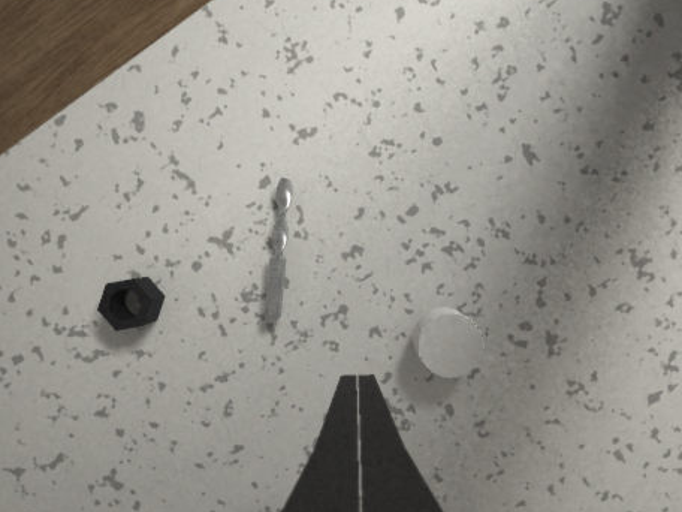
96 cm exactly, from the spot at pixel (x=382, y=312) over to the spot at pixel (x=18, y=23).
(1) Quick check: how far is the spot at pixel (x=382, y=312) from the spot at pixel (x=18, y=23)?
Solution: 96 cm.
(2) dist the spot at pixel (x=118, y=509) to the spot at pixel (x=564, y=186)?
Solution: 29 cm.
